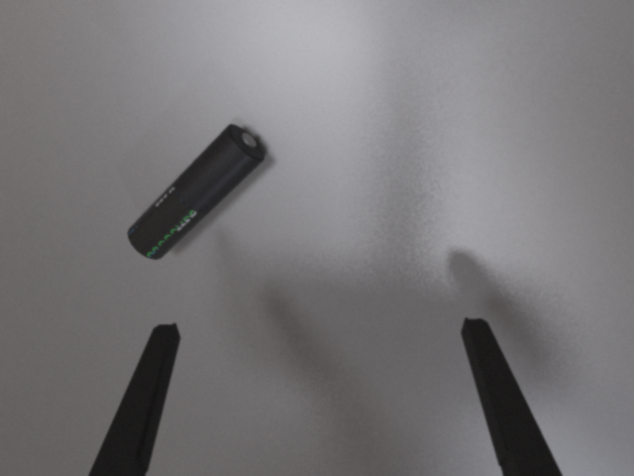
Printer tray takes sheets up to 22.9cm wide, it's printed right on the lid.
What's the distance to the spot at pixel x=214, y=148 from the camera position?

14cm.

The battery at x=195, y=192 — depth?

It's roughly 14.4cm from the lens.

